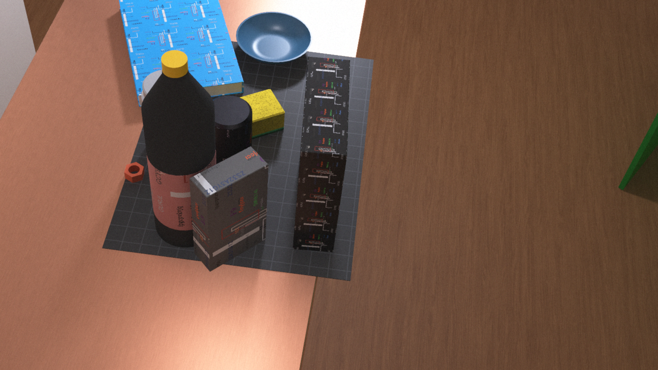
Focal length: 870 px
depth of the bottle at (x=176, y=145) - 41in
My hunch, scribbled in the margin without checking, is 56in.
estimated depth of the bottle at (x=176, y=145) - 41in
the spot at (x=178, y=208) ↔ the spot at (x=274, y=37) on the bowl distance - 18in
